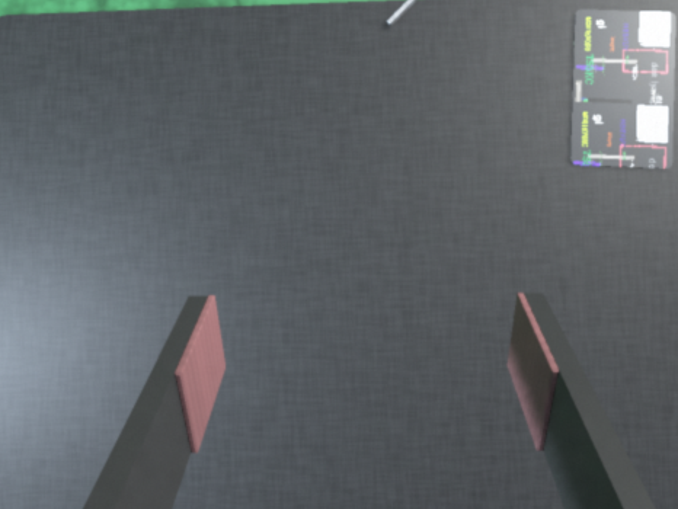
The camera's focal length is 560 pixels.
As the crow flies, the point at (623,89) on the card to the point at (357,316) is 7.5 inches.
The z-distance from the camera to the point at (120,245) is 12.4 inches.
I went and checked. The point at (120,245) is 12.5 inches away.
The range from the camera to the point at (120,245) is 12.5 inches.
